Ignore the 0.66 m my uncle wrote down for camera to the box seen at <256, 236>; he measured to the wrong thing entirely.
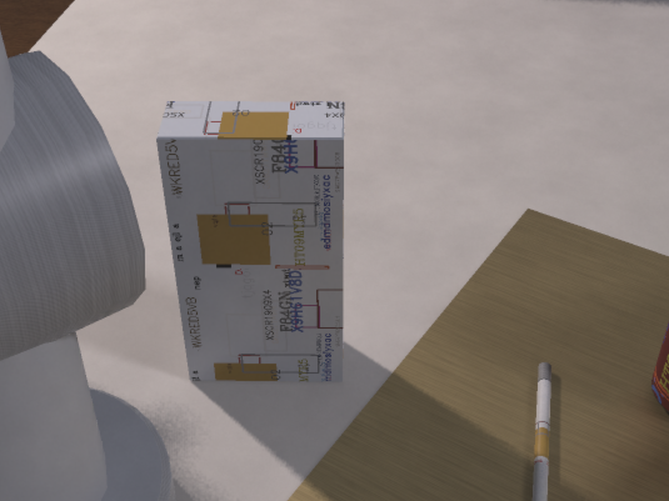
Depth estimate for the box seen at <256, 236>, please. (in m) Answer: 0.488
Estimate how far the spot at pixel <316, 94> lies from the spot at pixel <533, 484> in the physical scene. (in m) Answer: 0.423
